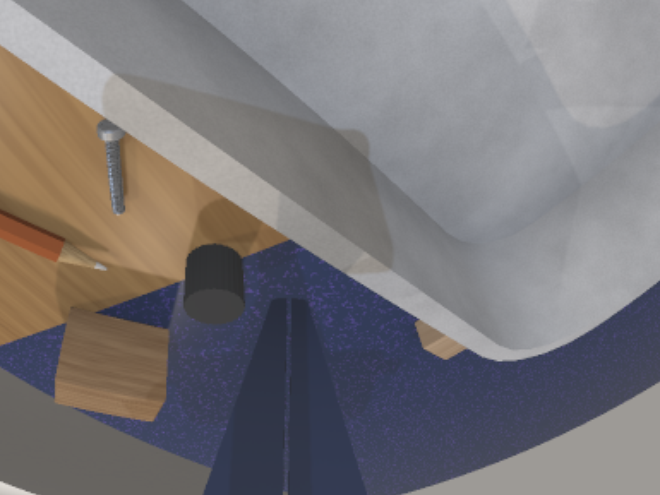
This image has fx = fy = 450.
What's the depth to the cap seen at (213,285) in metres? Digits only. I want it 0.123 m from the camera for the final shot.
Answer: 0.164
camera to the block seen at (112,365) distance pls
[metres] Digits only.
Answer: 0.187
